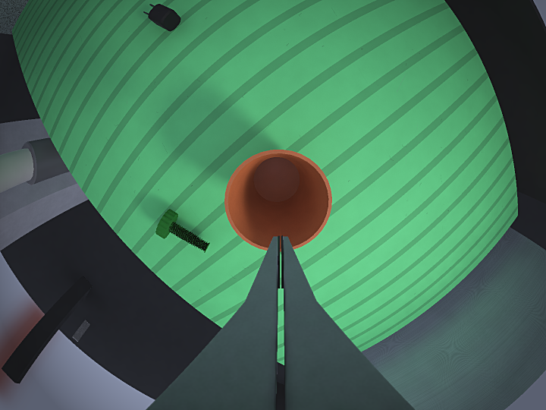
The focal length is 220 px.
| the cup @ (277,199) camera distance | 10.4 inches |
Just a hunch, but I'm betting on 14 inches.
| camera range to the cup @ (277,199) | 10.4 inches |
